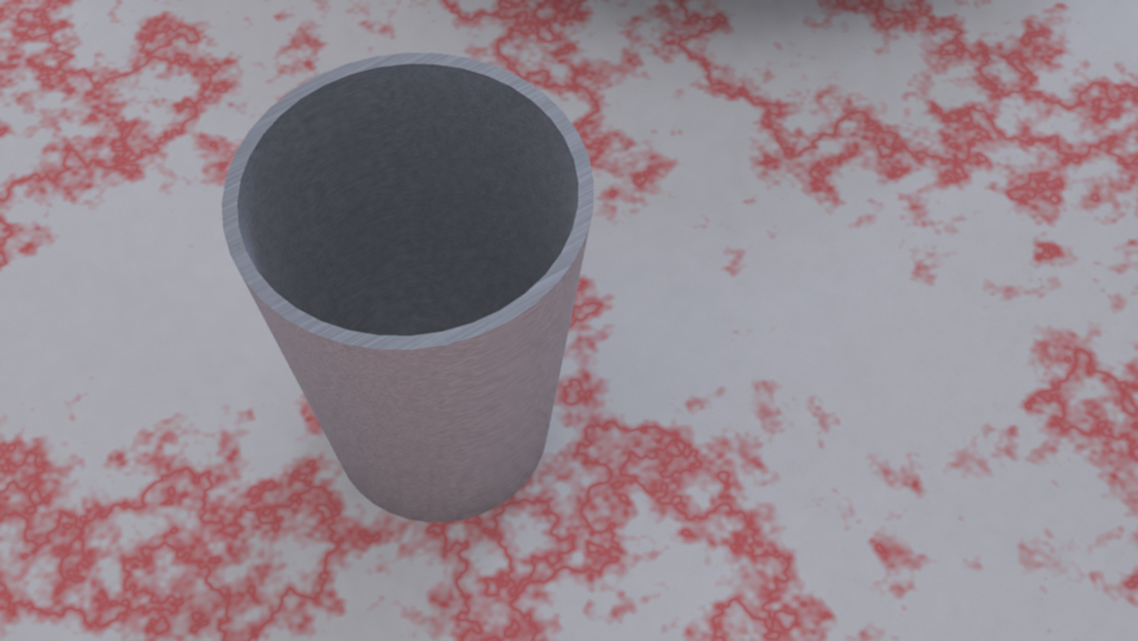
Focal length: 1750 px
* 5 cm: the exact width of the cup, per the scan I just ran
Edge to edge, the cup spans 5 cm.
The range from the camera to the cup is 29.1 cm.
